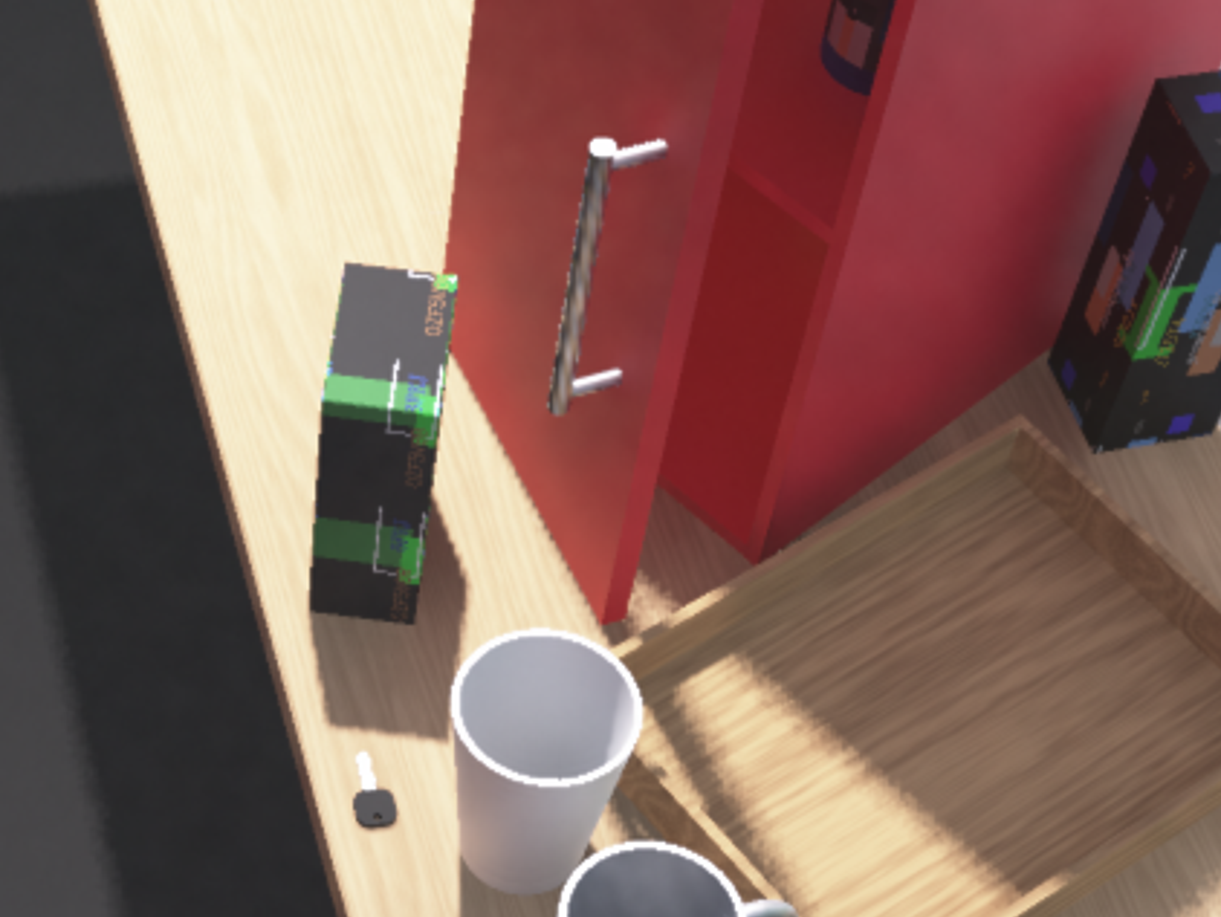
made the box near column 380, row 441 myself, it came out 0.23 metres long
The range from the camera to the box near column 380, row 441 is 1.66 metres.
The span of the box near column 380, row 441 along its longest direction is 0.23 metres.
